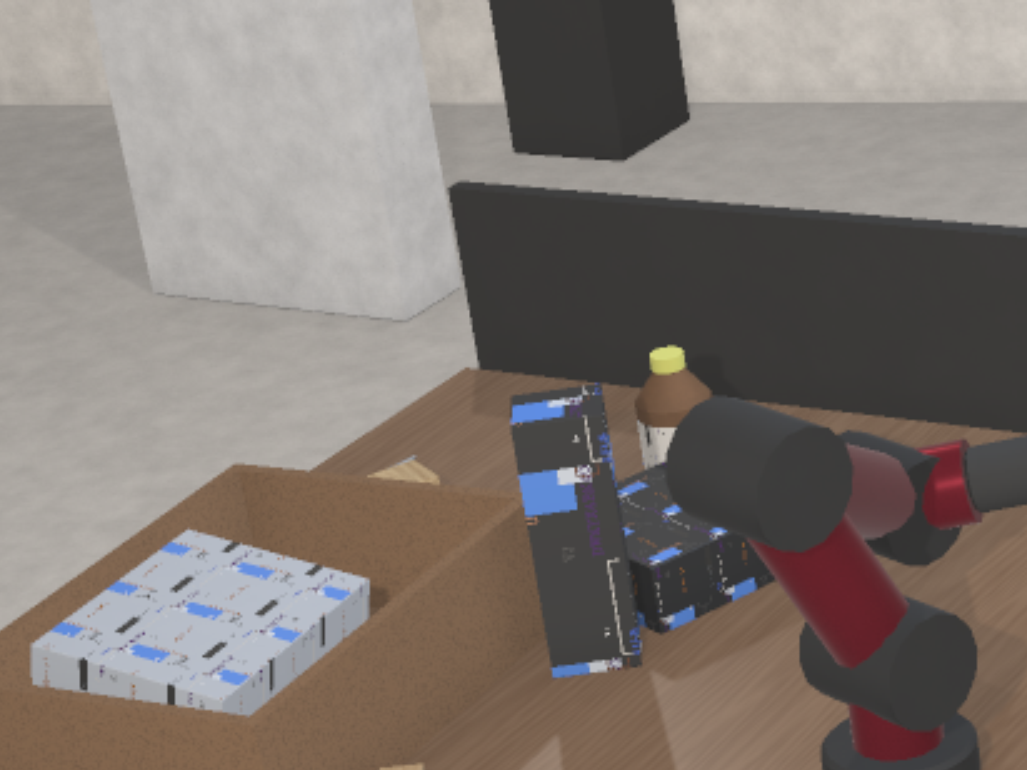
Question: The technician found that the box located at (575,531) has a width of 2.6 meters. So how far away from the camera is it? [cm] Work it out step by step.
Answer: 2.6 meters can't be right, so I'll go by the picture.
Real size ≈ 7.2 cm
Edges: (530, 538), (622, 524)
Size in pixels = √((622 − 530)² + (538 − 524)²) = 93 px
Focal length ≈ 3340 px
Distance = focal length × real size ÷ size in pixels = 3340 × 7.2 ÷ 93 = 258.6 cm
